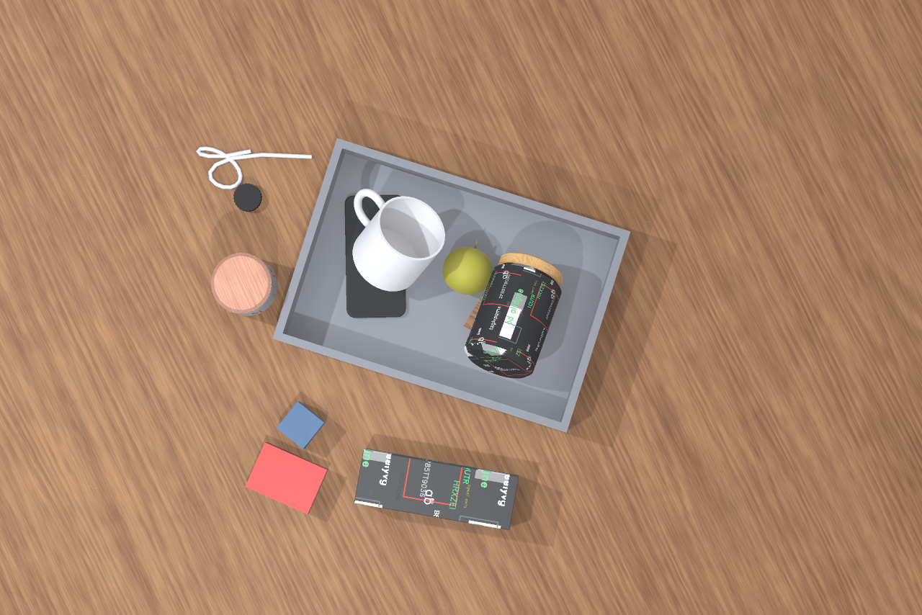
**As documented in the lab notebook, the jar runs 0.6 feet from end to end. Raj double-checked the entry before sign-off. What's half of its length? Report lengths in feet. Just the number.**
0.3

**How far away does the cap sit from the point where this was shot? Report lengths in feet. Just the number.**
14.1

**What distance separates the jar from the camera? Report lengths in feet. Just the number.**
13.7

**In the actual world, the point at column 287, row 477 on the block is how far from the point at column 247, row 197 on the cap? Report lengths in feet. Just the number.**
1.4

